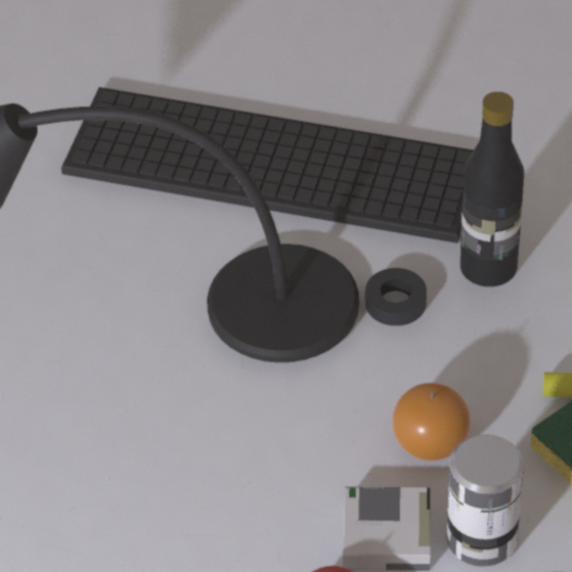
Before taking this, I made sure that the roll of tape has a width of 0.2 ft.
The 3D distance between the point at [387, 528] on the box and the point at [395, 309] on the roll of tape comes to 0.9 ft.
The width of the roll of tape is 0.2 ft.
